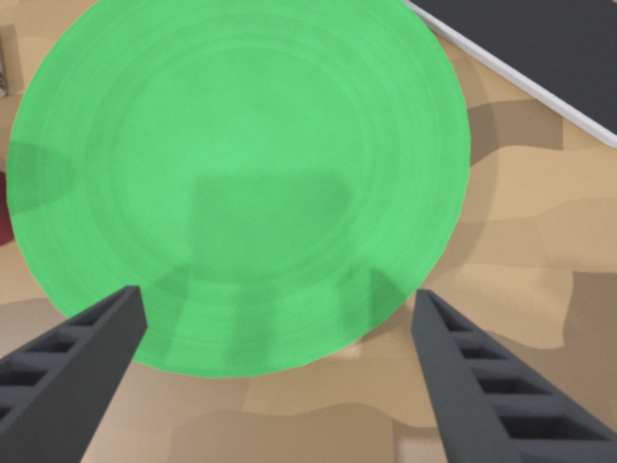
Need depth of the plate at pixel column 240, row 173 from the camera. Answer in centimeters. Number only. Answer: 21.6
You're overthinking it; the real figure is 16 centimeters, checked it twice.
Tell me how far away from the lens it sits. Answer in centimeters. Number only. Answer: 16
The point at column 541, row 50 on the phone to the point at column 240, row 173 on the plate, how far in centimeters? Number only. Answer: 13.4
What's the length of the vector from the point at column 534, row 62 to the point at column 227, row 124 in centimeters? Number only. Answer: 12.9
